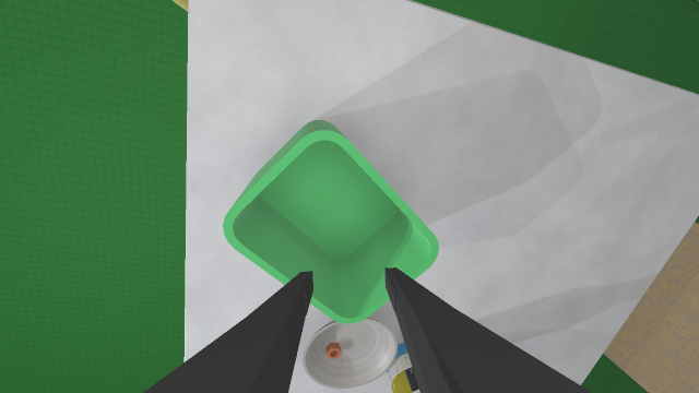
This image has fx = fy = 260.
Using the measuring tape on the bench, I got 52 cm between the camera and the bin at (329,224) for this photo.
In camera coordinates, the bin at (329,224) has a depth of 52 cm.
